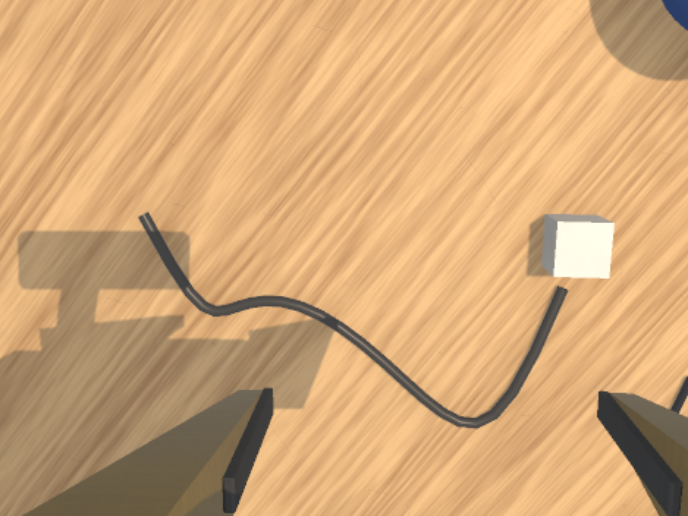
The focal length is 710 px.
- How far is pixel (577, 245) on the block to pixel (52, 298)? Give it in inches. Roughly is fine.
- about 10 inches
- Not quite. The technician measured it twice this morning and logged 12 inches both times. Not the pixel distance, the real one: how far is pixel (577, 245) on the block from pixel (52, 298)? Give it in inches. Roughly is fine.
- 12 inches
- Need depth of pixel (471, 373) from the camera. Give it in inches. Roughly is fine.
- about 17 inches
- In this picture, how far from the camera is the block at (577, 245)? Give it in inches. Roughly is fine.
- about 15 inches
